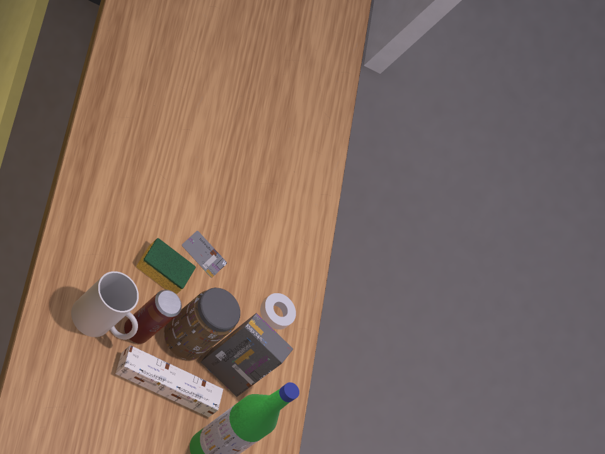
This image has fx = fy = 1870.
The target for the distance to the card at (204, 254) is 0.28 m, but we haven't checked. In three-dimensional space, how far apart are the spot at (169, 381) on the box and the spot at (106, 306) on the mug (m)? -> Around 0.2 m
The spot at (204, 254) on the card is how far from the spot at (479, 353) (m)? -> Around 1.49 m
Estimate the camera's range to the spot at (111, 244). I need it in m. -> Around 3.48 m
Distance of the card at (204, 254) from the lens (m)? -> Around 3.58 m
